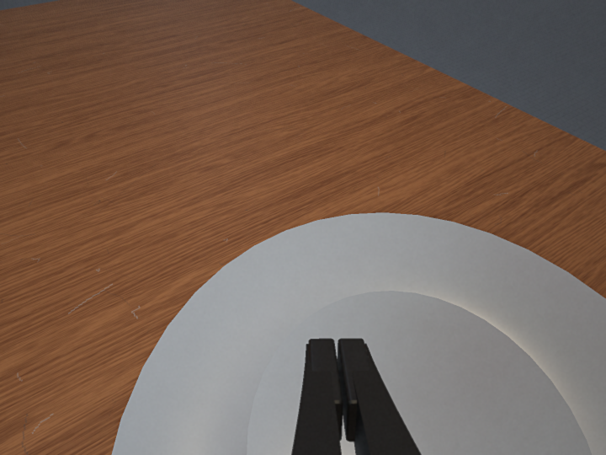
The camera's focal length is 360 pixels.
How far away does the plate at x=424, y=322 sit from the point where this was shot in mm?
203

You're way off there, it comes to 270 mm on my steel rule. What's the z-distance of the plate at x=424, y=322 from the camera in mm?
270

